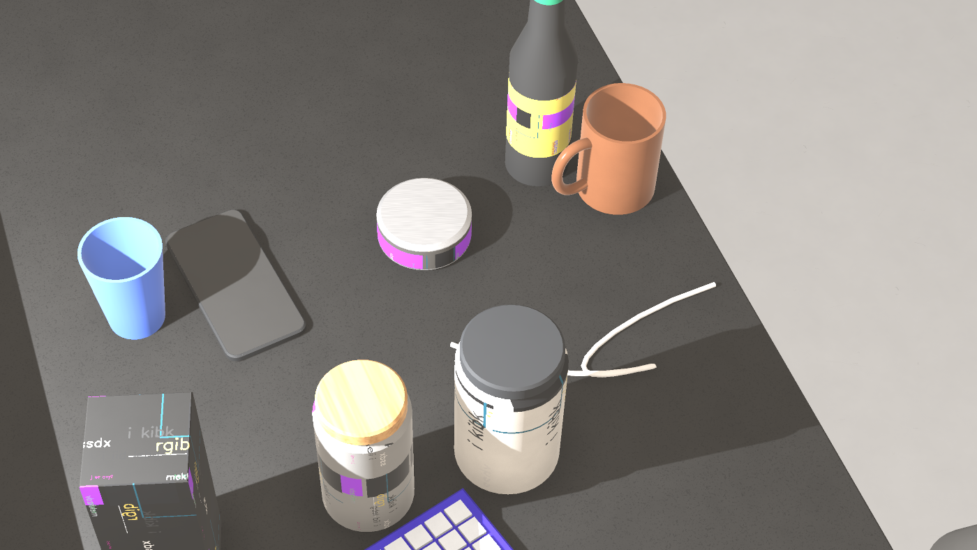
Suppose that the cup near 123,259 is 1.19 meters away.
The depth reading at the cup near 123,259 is 1.19 meters.
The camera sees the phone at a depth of 1.22 meters.
